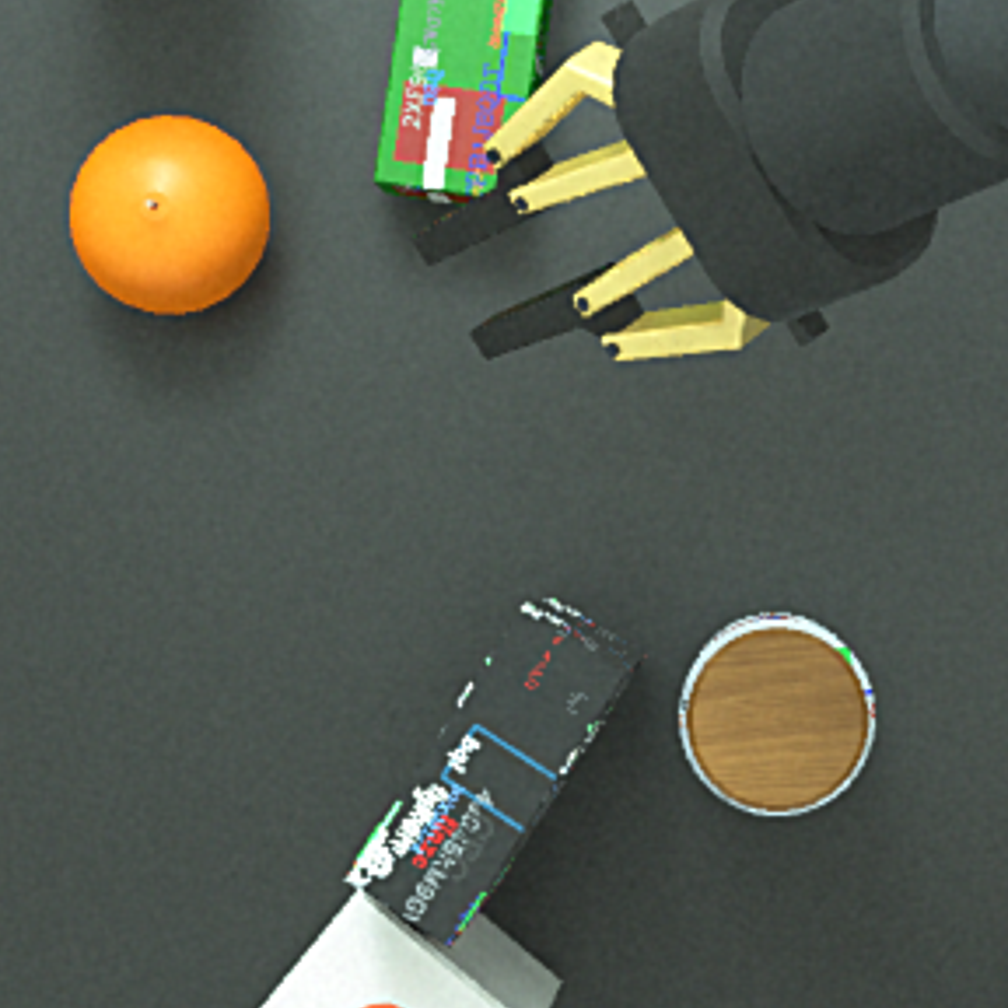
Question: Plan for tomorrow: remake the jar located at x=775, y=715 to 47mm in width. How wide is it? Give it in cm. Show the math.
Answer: Distance ≈ 104.6 cm
Endpoints: (707, 647), (845, 786)
Span in the image = √((845 − 707)² + (786 − 647)²) = 196 px
Focal length ≈ 3450 px
Real span = distance × span in the image ÷ focal length = 104.6 × 196 ÷ 3450 = 5.9 cm
